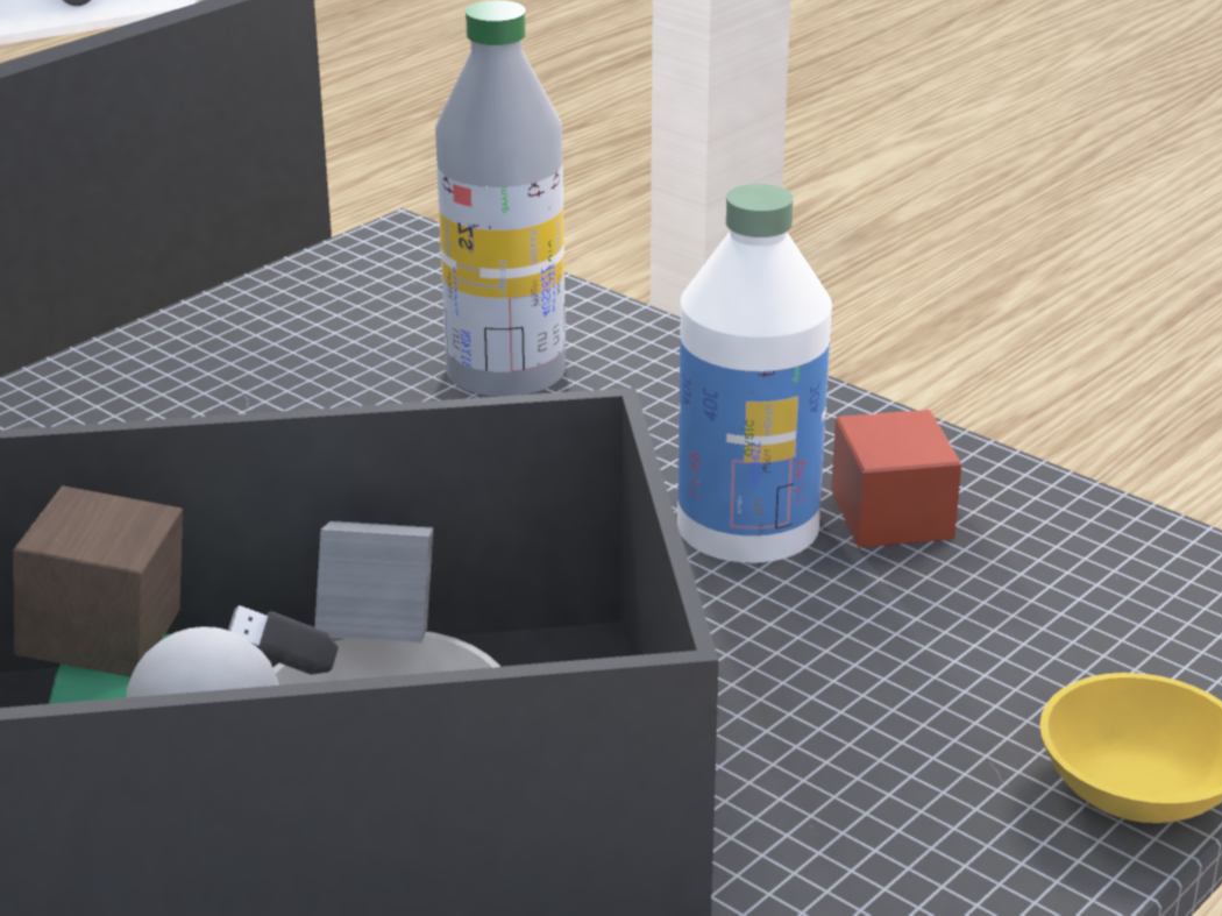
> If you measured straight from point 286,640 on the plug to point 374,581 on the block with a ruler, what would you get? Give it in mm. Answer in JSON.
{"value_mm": 60}
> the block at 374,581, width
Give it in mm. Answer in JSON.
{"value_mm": 44}
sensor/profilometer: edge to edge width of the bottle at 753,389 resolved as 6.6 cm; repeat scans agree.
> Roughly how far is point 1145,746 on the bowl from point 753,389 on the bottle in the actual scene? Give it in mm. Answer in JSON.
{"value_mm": 229}
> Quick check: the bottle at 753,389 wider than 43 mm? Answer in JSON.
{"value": true}
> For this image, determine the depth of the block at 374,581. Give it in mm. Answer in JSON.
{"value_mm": 851}
